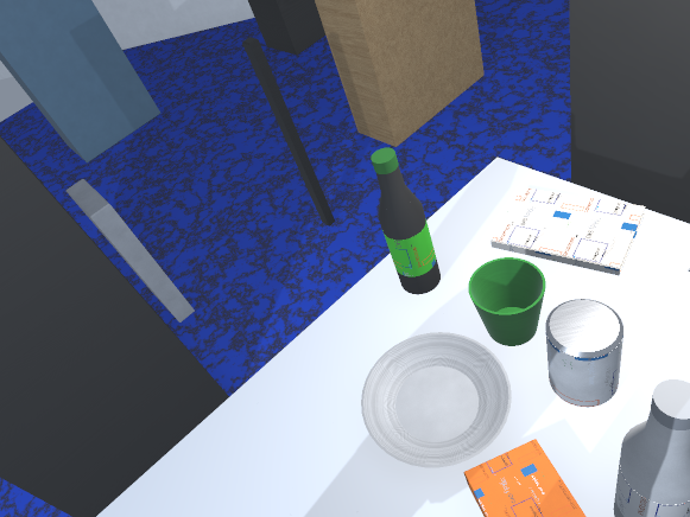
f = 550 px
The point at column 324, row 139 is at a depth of 261.2 centimeters.
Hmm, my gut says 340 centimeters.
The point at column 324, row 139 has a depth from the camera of 261.2 centimeters.
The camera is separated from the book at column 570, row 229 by 78.6 centimeters.
